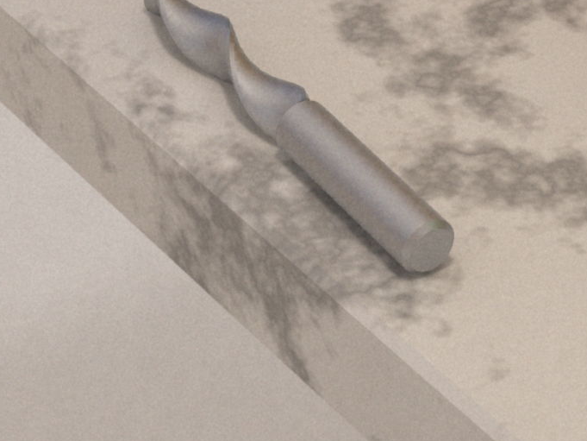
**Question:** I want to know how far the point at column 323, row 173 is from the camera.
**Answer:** Somewhere near 19.8 in.

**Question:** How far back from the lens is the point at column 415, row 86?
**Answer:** Around 21.1 in.

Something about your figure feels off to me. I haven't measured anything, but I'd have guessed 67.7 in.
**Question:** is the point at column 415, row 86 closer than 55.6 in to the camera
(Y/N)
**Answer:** Y

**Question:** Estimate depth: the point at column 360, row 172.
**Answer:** Roughly 19.5 in.

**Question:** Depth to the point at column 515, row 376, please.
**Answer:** Somewhere near 18.4 in.

